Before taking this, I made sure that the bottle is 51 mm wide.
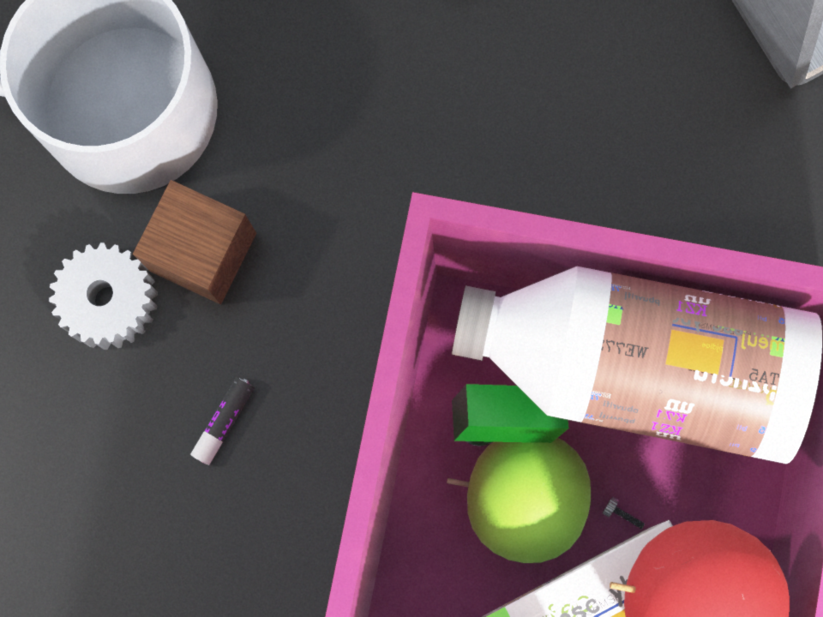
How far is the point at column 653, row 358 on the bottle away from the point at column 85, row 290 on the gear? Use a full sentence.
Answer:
As the crow flies, the point at column 653, row 358 on the bottle to the point at column 85, row 290 on the gear is 234 mm.
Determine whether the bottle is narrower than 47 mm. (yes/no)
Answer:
no
